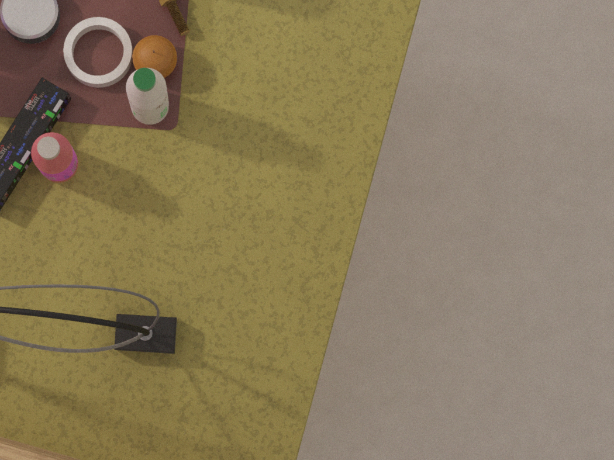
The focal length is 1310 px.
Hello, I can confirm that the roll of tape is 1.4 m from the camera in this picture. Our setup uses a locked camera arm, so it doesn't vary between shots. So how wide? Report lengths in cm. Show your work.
Distance from the camera: about 140.0 cm (your figure)
Opposite edges: (64, 52), (132, 52)
Apparent span = 132 - 64 = 68 px
True span = distance from the camera * apparent span / focal length = 140.0 * 68 / 1310 = 7.3 cm
